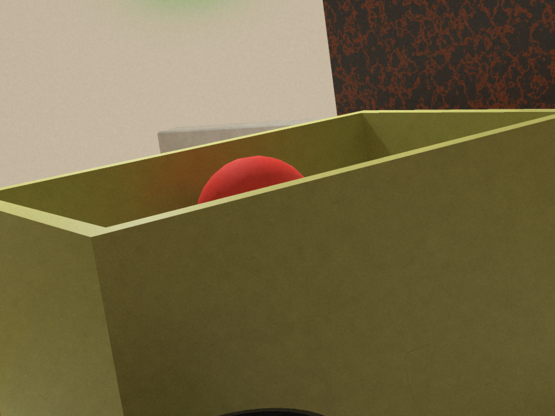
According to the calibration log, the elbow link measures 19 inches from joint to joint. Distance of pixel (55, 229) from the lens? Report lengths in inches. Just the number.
14.6
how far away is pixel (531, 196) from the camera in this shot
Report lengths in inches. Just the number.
18.8
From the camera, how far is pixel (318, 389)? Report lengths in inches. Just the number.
16.1
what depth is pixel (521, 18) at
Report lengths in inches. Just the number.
184.6
